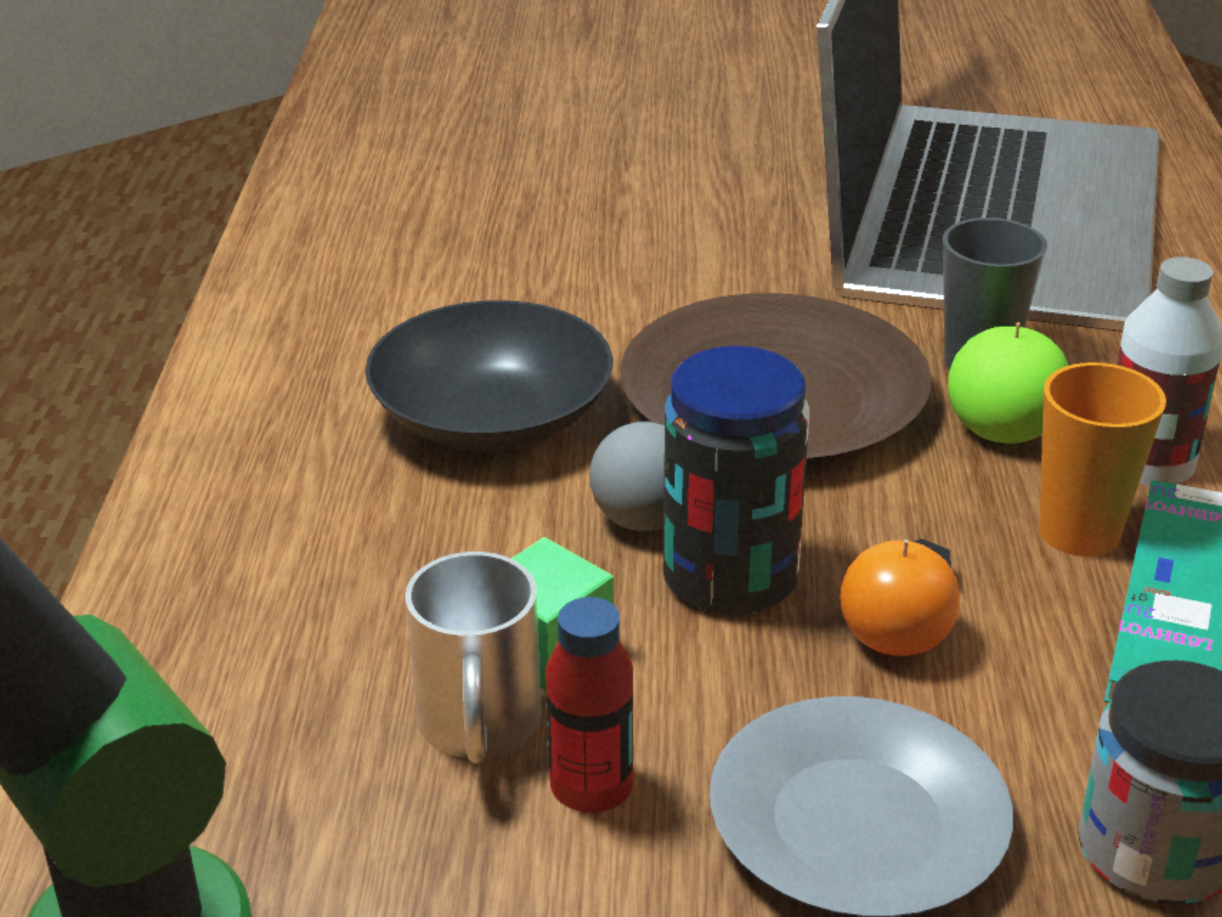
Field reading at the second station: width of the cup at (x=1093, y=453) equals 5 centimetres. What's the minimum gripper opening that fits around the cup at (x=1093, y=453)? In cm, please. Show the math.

Physical span = 5.0 cm (your figure)
So the width is 5.0 cm.
